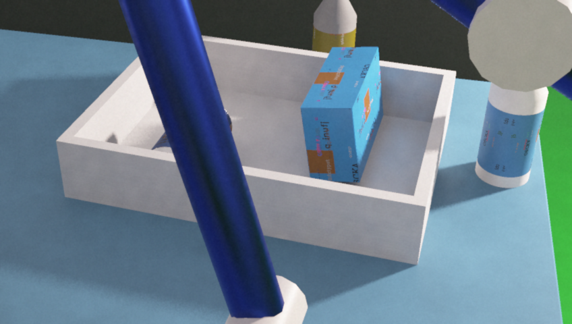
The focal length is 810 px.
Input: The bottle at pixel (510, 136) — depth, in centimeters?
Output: 91
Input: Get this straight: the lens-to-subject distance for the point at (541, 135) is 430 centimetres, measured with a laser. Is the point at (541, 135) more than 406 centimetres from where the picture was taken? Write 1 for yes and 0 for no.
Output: 1
